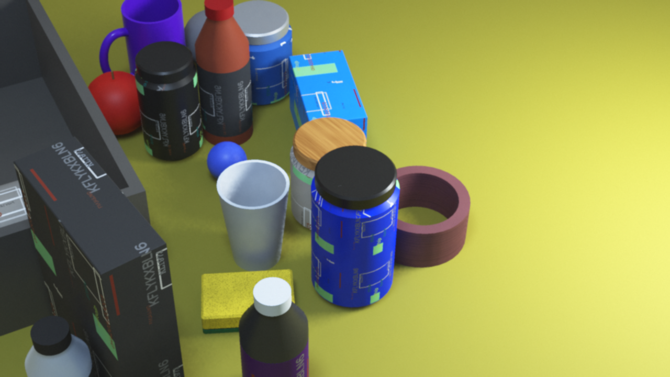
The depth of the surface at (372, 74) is 128 cm.
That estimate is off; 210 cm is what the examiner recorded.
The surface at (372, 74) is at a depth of 210 cm.
